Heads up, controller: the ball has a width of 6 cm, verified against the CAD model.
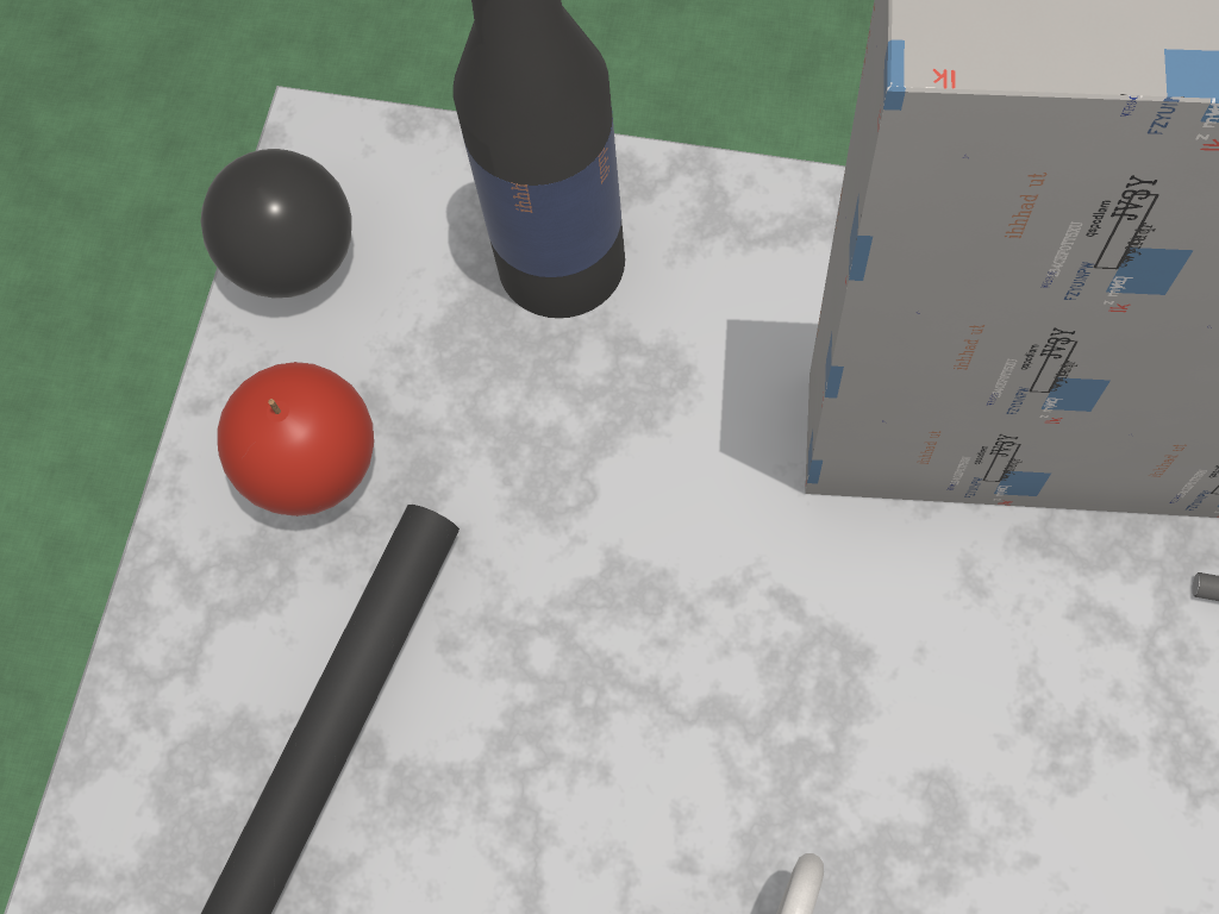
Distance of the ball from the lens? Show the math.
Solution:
Physical size = 6.0 cm (from the question)
Endpoints: (201, 223), (351, 223)
Apparent size = 351 - 201 = 150 px
Focal length ≈ 1480 px
Distance from the camera = focal length * physical size / apparent size = 1480 * 6.0 / 150 = 59.2 cm
